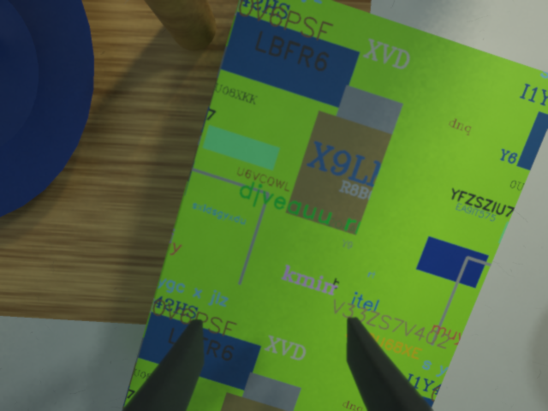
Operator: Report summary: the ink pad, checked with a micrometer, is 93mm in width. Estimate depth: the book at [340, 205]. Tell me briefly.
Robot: The camera depth at the book at [340, 205] is 131mm.
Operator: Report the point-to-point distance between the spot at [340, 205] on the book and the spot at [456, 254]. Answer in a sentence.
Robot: In the real scene, the spot at [340, 205] on the book and the spot at [456, 254] are separated by 59mm, point to point.
